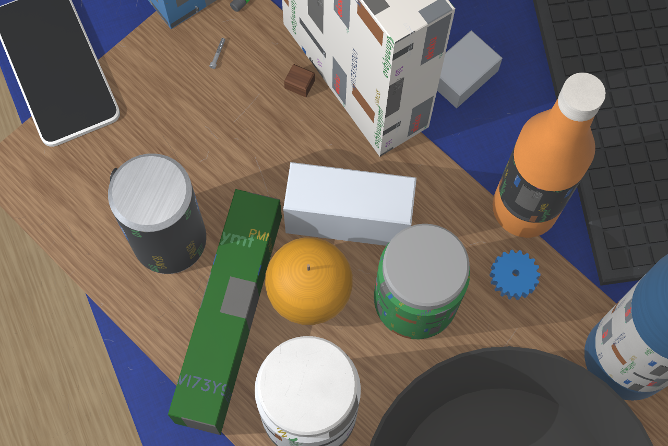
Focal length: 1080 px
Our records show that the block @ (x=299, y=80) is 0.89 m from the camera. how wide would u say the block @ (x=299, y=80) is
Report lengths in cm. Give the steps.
Distance ≈ 89.0 cm (as stated)
Edges: (287, 75), (311, 85)
Apparent size = √((311 - 287)² + (85 - 75)²) = 26 px
Actual size = distance × apparent size / focal length = 89.0 × 26 / 1080 = 2.1 cm
